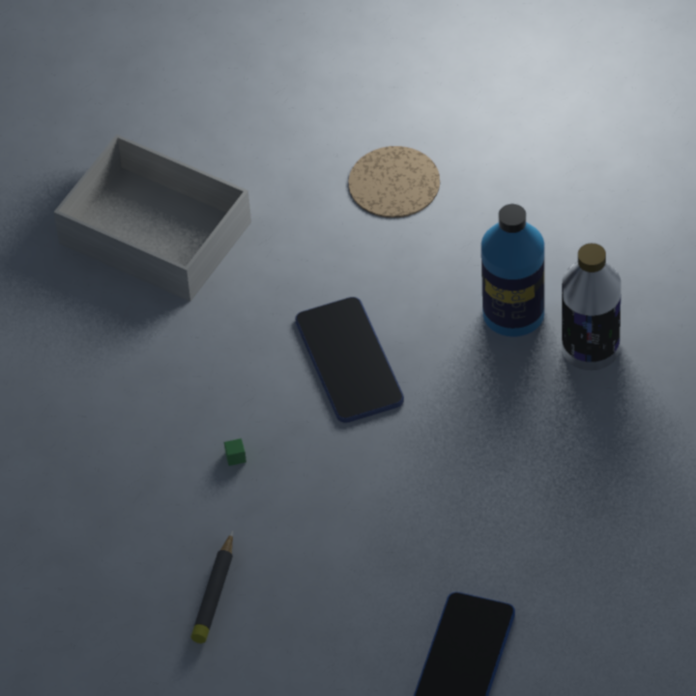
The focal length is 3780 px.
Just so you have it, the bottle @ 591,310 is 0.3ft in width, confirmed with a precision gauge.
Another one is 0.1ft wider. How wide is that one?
That comes to 0.4ft.

